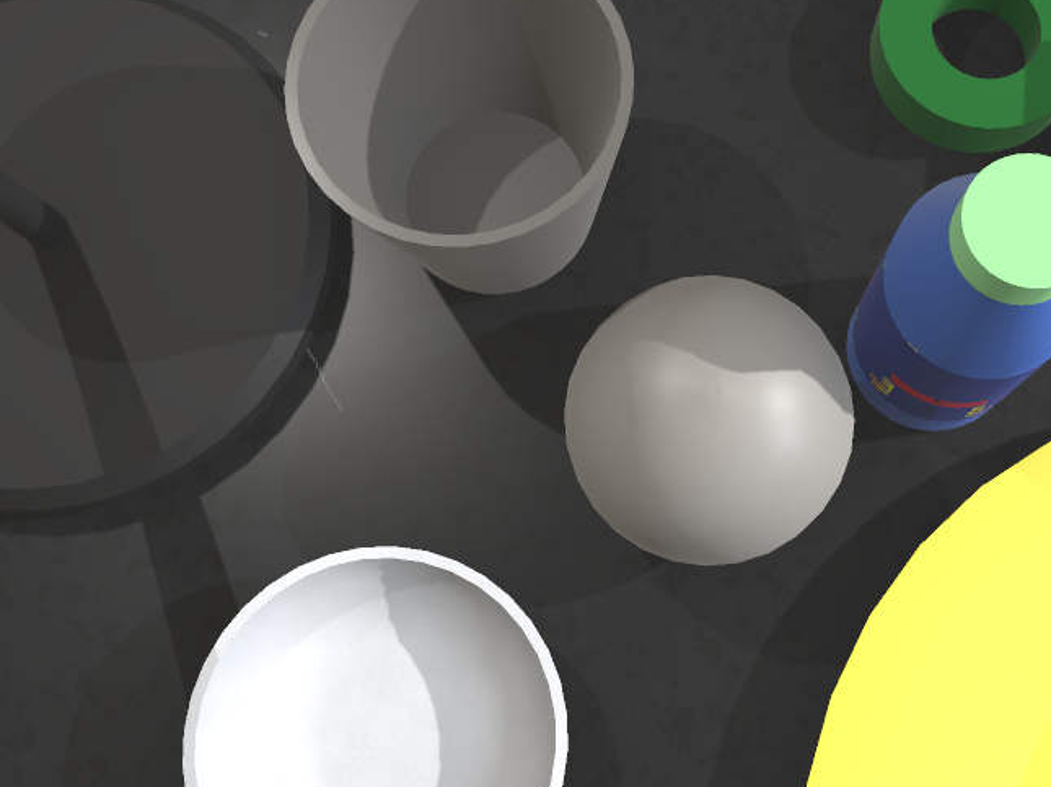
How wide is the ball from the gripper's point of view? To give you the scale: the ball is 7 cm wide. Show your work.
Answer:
Real span ≈ 7.0 cm (given)
So the width is 7.0 cm.
